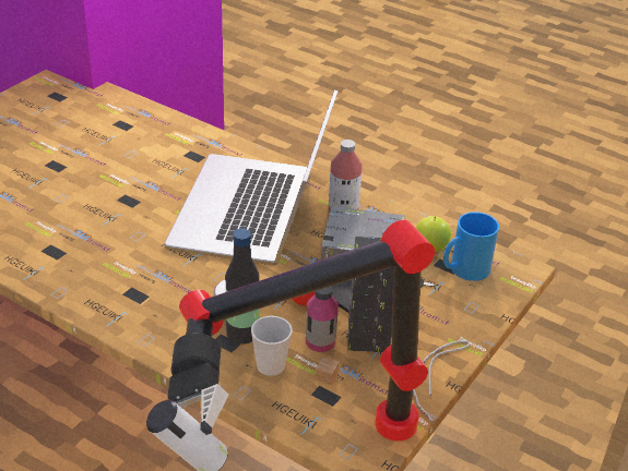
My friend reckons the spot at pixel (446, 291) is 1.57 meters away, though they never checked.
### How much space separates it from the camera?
Approximately 1.95 meters

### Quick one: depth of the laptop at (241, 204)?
Approximately 2.13 meters

